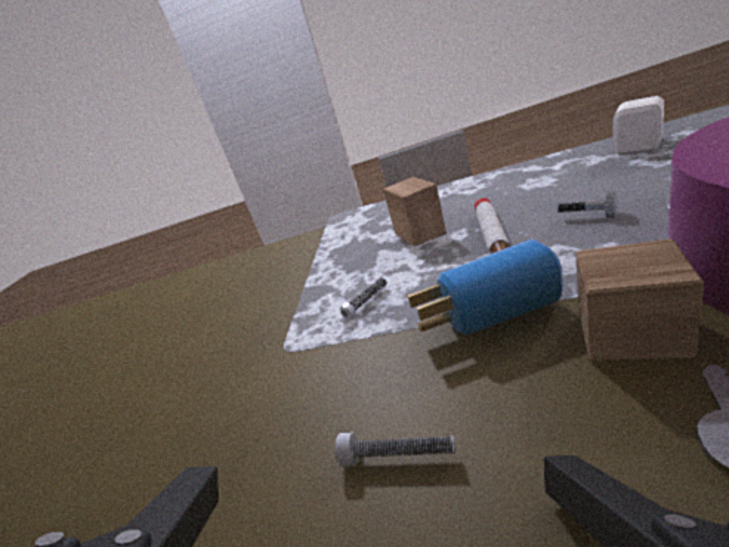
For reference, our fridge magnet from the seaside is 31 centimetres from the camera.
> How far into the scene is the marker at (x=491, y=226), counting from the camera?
26.7 centimetres
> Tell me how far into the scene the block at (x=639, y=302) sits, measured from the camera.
14.9 centimetres
